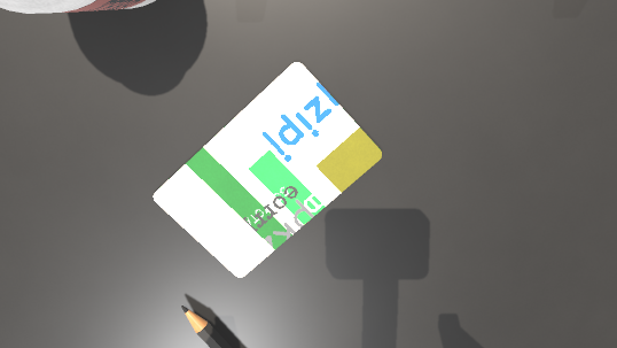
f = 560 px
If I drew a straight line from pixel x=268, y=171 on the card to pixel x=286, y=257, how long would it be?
0.041 m
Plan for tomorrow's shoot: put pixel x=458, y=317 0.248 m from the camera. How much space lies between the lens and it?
0.257 m
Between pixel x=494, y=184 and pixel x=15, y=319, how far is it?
0.224 m
